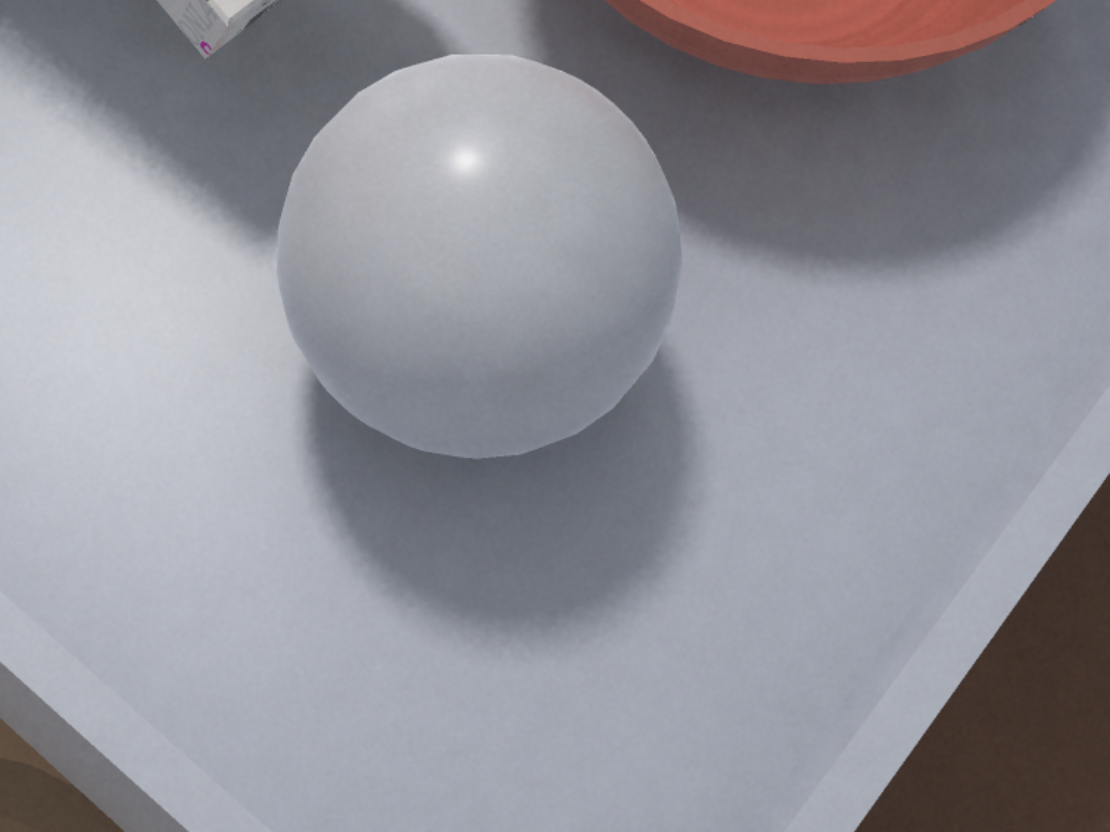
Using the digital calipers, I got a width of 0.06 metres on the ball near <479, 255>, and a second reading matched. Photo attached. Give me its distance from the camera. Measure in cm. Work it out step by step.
Real size ≈ 6.0 cm, as given
Edge pixels: (277, 256), (680, 256)
Size in the image = 680 − 277 = 403 px
Focal length ≈ 1930 px
Depth = focal length × real size ÷ size in the image = 1930 × 6.0 ÷ 403 = 28.7 cm
